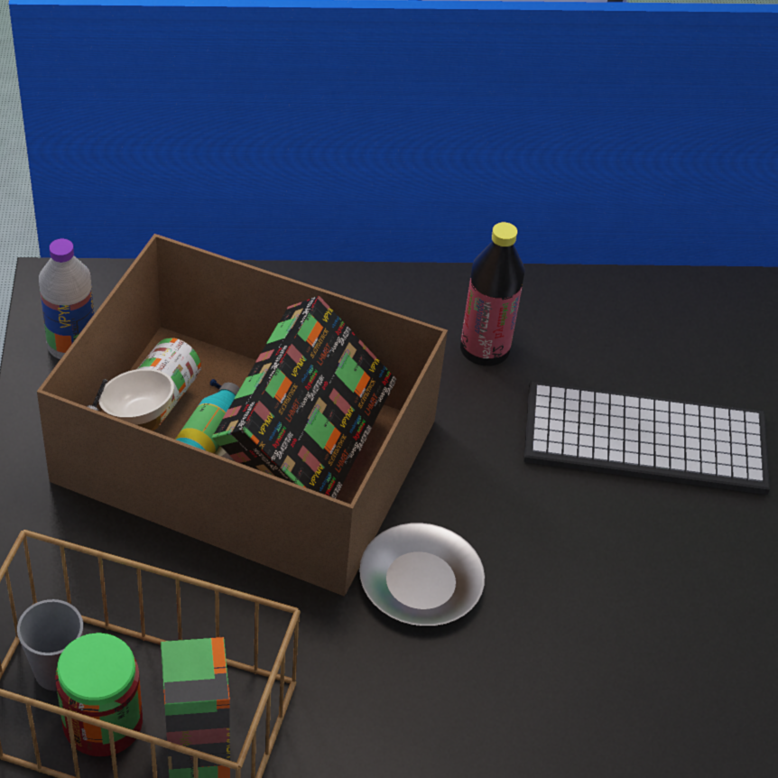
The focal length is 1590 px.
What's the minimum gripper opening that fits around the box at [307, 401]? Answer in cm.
16 centimetres.
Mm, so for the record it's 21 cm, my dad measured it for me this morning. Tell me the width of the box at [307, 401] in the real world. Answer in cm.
21 centimetres.
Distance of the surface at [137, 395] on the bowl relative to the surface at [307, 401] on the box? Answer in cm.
27 centimetres.
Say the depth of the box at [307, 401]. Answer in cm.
240 centimetres.
